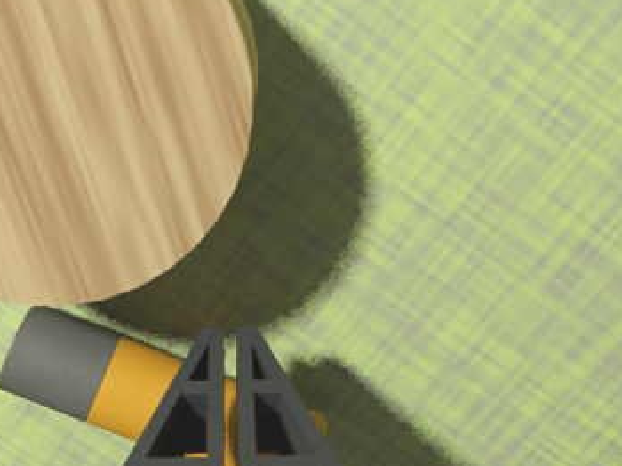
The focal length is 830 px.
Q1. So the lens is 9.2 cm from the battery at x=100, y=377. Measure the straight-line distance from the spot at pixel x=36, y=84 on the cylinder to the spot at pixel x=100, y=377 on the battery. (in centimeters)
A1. Roughly 3.5 cm.

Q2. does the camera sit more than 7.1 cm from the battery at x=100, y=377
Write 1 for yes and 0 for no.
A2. 1

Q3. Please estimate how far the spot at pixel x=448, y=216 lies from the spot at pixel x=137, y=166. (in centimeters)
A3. Roughly 3.9 cm.

